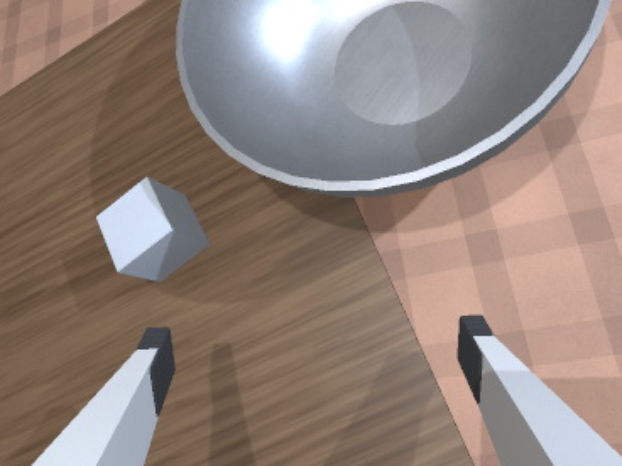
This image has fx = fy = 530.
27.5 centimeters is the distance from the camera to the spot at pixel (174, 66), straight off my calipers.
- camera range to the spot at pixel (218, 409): 22.3 centimeters
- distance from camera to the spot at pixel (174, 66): 27.5 centimeters
